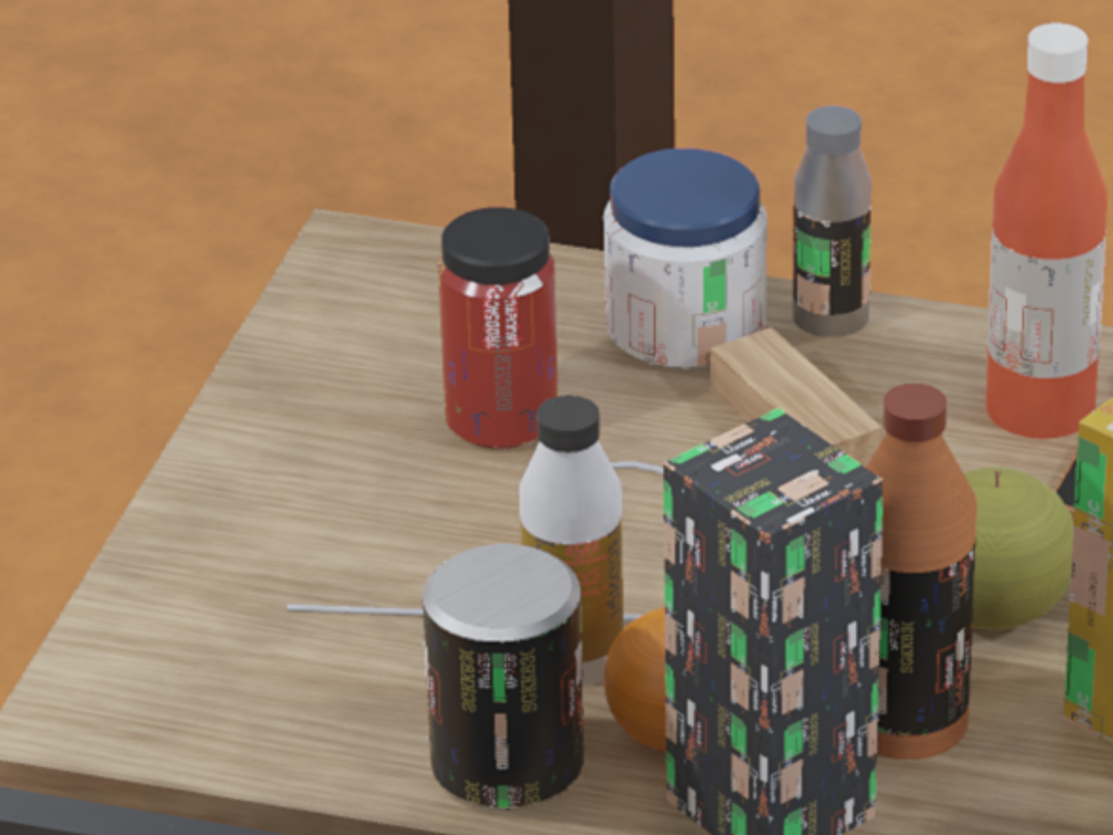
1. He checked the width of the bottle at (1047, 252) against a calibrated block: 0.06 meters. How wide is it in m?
0.06 meters
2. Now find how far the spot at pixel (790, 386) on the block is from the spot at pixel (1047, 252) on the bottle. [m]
0.17 meters
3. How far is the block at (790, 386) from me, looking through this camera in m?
2.54 meters
